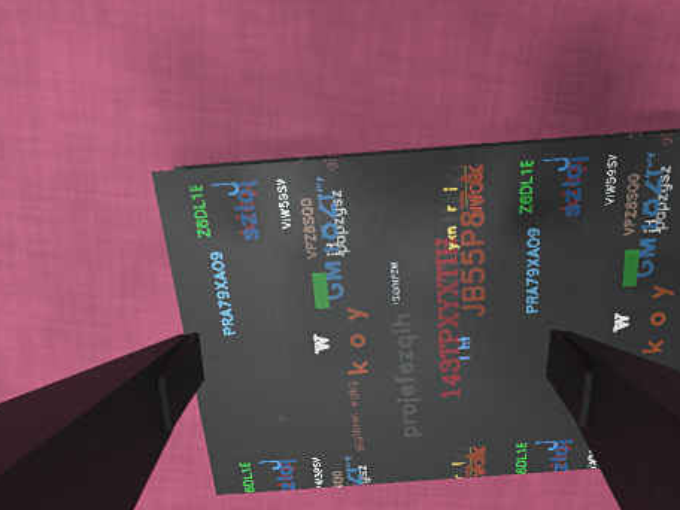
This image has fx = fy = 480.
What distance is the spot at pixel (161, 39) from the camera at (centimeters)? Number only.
18
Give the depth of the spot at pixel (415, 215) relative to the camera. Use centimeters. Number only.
17.1
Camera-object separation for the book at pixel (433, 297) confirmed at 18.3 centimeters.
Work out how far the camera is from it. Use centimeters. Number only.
18.3
